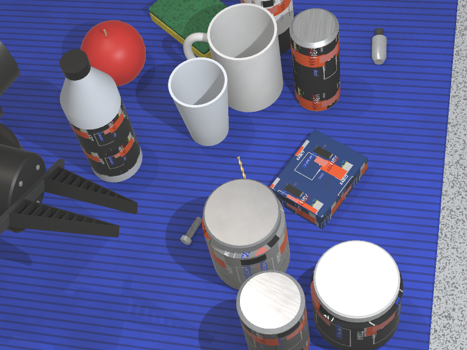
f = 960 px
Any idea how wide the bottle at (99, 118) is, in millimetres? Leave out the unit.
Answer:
62
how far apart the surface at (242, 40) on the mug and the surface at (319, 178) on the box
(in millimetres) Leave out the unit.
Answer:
206
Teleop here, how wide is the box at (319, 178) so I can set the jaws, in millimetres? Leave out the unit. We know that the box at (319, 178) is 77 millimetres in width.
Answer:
77
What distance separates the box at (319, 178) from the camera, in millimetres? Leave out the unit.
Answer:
1101
